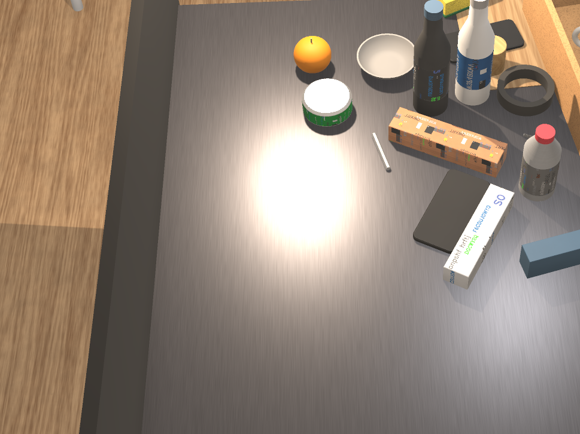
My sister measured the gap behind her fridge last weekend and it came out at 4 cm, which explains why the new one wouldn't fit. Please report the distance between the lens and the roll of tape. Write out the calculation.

Actual span ≈ 9.4 cm
Opposite edges: (497, 87), (553, 93)
Span in pixels = √((553 − 497)² + (93 − 87)²) = 56 px
Focal length ≈ 1180 px
Distance = focal length × actual span ÷ span in pixels = 1180 × 9.4 ÷ 56 = 198.1 cm
